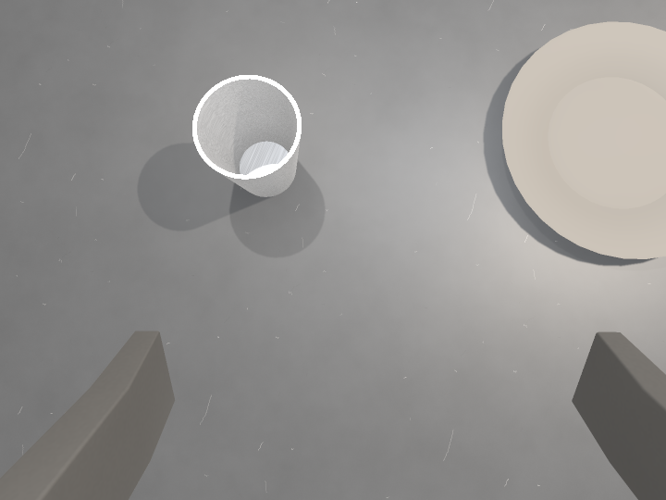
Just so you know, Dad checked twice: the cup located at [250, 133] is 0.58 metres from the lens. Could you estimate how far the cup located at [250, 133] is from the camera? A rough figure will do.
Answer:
0.58 metres
